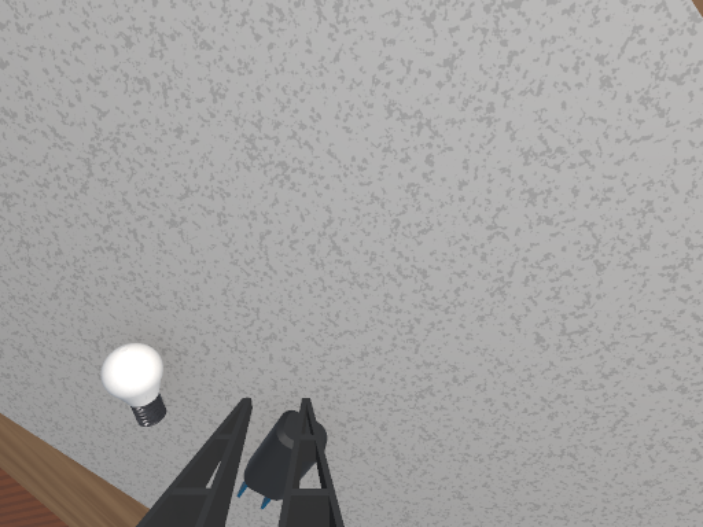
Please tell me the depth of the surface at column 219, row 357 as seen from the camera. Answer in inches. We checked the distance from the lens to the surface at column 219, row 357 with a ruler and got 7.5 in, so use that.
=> The camera is 7.5 in from the surface at column 219, row 357.
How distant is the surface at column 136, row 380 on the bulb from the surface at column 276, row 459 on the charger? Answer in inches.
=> It comes to 2.8 in.
